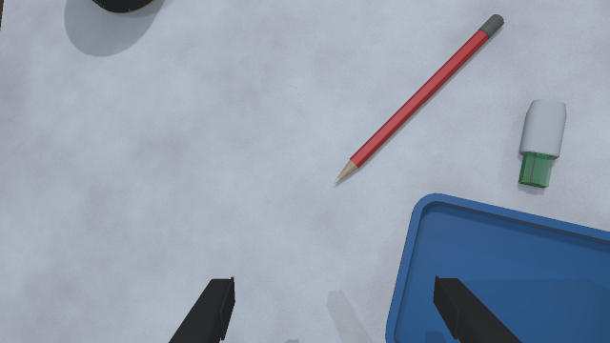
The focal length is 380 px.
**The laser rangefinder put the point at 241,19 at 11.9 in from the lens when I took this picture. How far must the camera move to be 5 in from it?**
That would be 6.9 in.

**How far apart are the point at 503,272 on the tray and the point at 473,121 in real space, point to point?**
It comes to 3.8 in.

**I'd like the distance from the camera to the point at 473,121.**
9.8 in from the camera.

